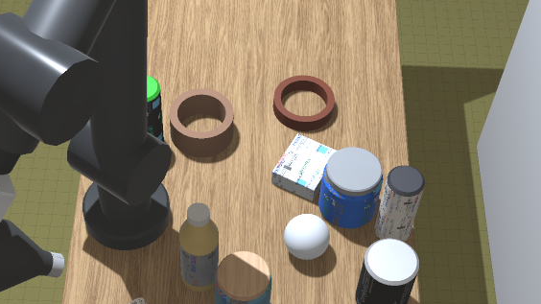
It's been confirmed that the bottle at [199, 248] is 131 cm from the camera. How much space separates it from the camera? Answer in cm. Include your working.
Depth = 131.0 cm (your figure)
So the depth is 131.0 cm.
